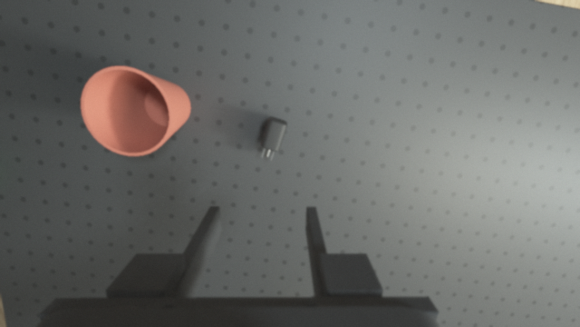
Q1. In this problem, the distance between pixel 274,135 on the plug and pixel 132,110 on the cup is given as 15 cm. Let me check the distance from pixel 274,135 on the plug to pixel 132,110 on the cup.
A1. 15 cm

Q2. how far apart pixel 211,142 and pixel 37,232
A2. 25.7 cm

